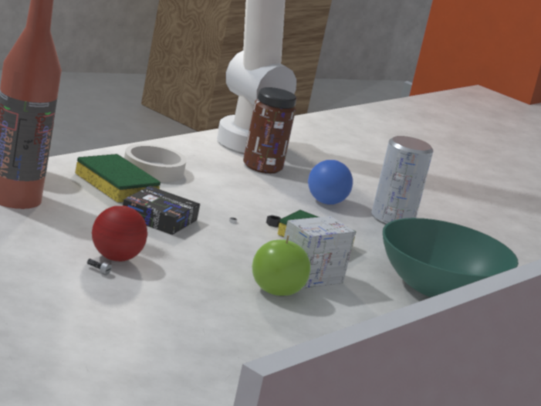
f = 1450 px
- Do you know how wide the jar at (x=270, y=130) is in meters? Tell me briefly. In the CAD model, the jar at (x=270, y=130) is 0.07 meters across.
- Using the given value, 0.07 m.
